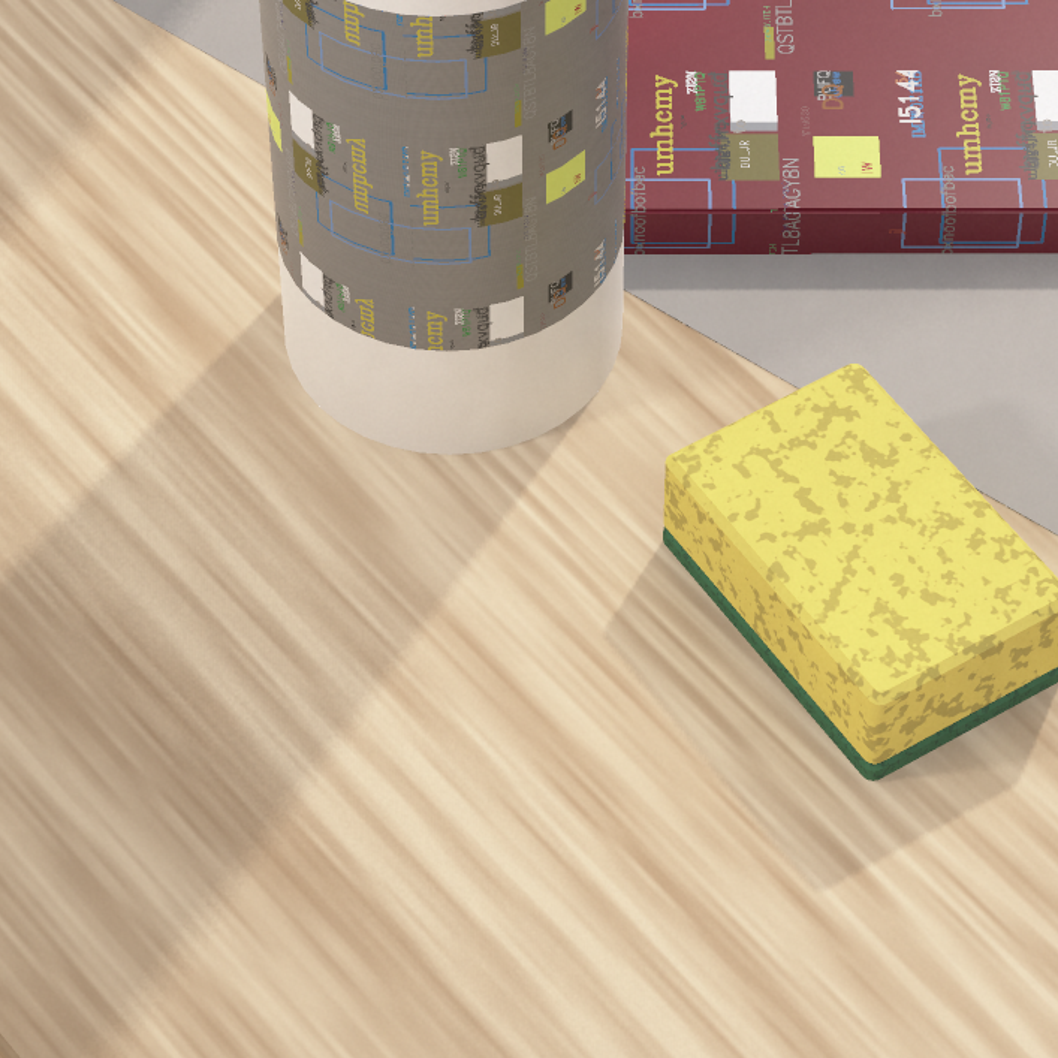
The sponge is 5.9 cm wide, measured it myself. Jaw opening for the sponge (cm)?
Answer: 5.9 cm
